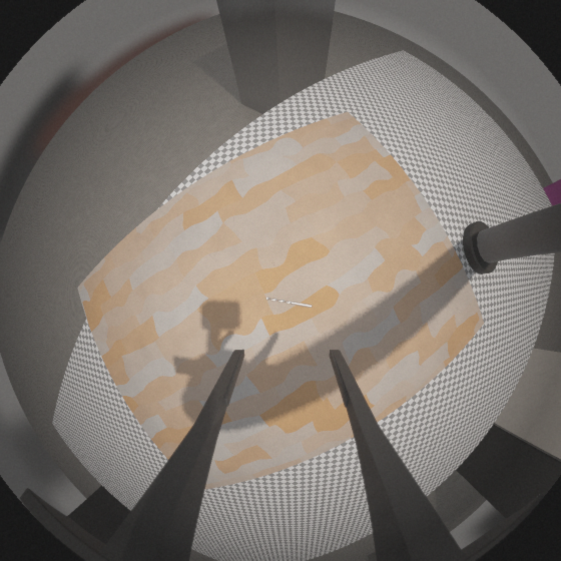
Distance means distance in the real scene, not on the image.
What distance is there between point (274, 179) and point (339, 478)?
0.474 m
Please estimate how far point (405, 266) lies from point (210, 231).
0.266 m
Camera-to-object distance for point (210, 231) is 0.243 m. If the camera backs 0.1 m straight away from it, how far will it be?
0.343 m
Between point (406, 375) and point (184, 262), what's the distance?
0.313 m
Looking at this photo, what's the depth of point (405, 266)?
0.232 m
